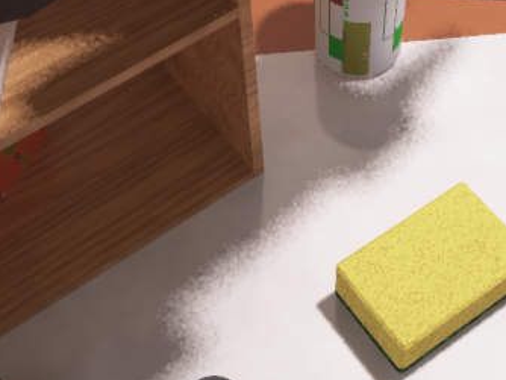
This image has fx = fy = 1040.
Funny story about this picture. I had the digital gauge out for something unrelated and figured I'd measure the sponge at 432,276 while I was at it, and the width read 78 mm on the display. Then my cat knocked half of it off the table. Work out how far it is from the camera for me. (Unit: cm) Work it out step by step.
Actual size: about 7.8 cm (from the question)
Edges: (398, 224), (470, 323)
Apparent size = sqrt((470 - 398)^2 + (323 - 224)^2) = 122 px
Distance = focal length * actual size / apparent size = 1040 * 7.8 / 122 = 66.5 cm
